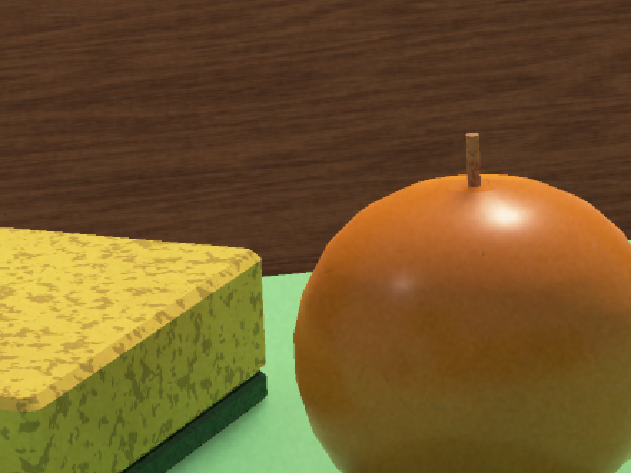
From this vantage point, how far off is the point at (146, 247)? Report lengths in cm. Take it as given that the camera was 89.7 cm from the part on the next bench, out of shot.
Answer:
96.8 cm
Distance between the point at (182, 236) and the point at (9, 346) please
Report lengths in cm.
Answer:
227.4 cm
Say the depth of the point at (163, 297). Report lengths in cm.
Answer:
93.3 cm
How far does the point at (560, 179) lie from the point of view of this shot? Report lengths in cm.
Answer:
324.7 cm
